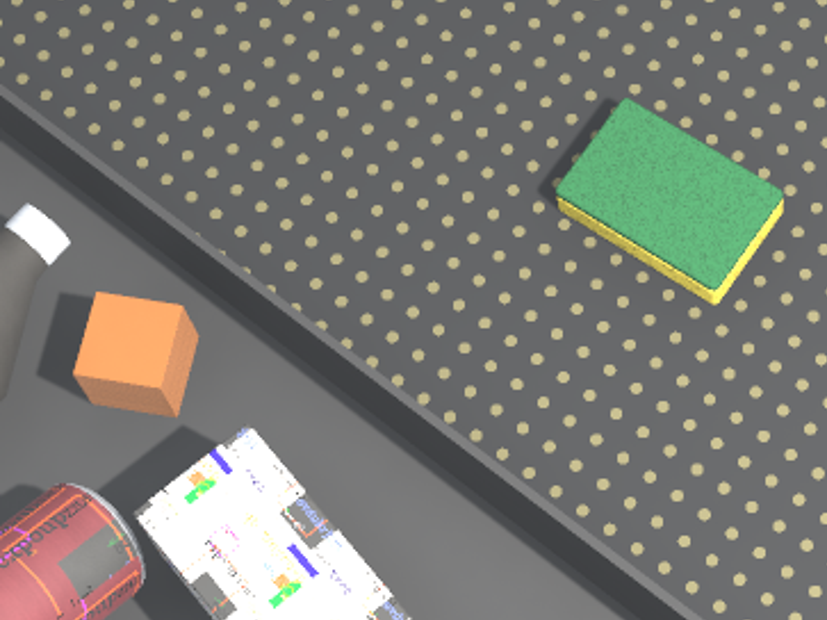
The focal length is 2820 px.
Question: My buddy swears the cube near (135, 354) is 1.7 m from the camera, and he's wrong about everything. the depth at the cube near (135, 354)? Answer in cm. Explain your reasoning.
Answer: True span ≈ 5.5 cm
Edge pixels: (82, 345), (190, 363)
Apparent span = sqrt((190 - 82)^2 + (363 - 345)^2) = 109 px
Distance = focal length * true span / apparent span = 2820 * 5.5 / 109 = 142.3 cm
